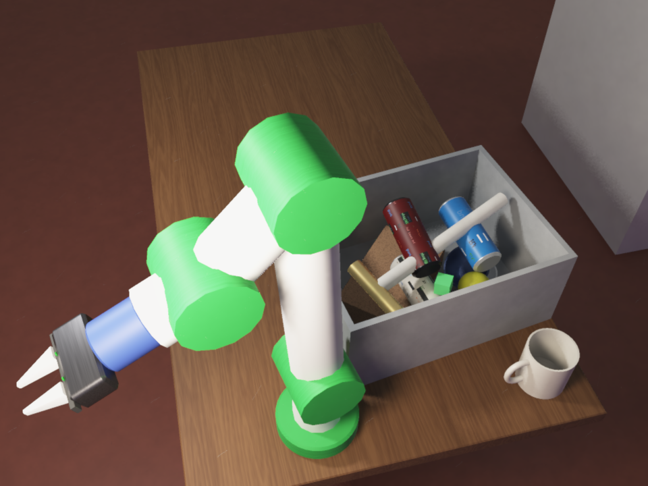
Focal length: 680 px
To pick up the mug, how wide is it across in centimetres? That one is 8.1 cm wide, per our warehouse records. 8.1cm
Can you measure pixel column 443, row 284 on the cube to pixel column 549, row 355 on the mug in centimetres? 23.6cm
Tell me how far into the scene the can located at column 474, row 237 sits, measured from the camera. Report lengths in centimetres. 118.6cm
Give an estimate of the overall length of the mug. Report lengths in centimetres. 11.8cm
